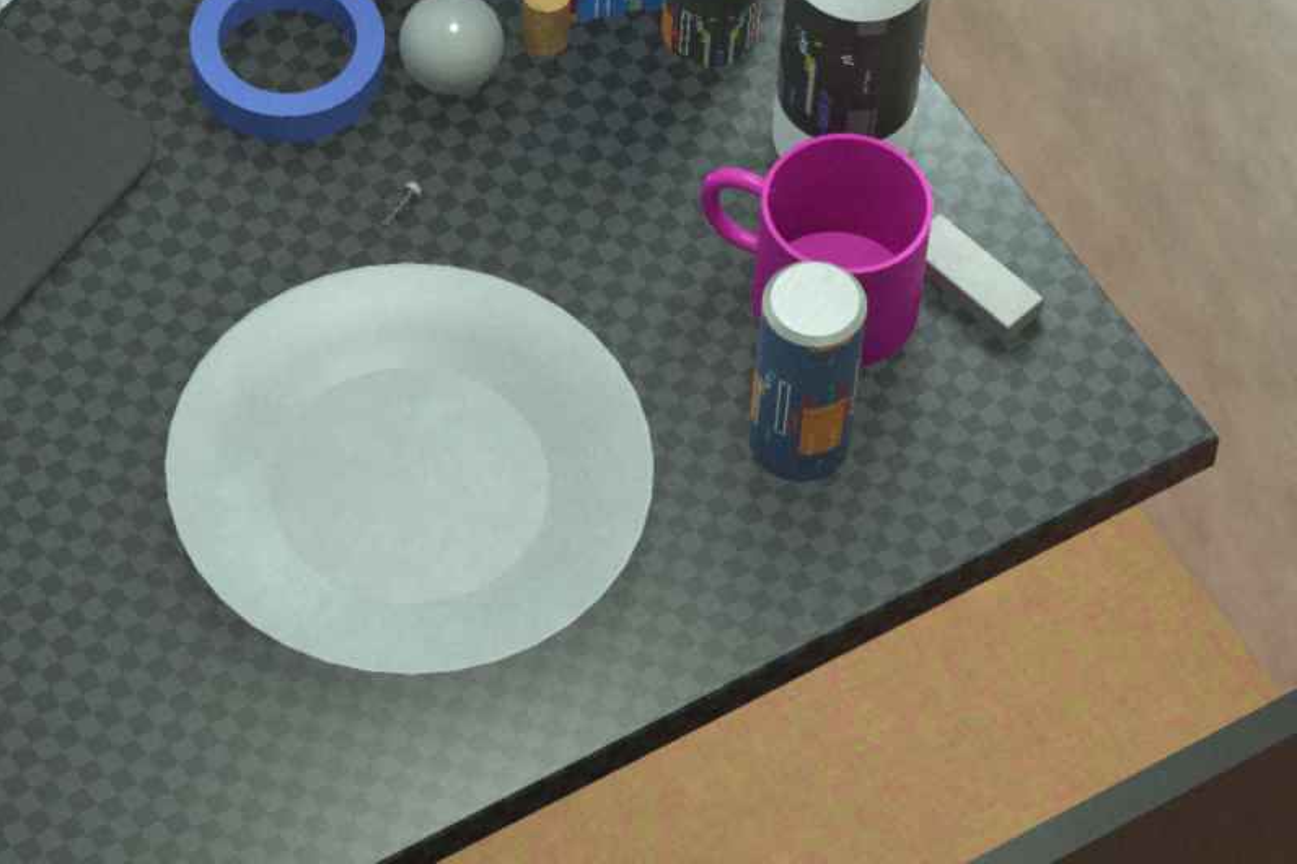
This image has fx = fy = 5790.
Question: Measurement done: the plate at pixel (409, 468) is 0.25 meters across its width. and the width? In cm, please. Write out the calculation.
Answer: Physical size = 25.0 cm (as stated)
No estimate is needed, so the answer is 25.0 cm.
